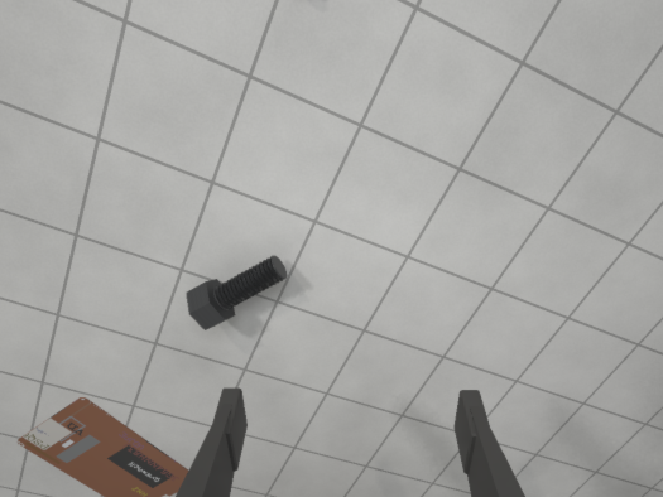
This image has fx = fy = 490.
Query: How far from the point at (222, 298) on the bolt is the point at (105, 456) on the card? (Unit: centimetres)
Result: 14
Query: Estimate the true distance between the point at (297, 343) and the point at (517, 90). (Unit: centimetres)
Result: 15.1
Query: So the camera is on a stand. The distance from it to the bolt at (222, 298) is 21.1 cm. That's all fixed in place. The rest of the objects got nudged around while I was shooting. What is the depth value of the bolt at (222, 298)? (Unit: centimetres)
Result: 21.1
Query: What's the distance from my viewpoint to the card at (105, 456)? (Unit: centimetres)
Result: 27.6
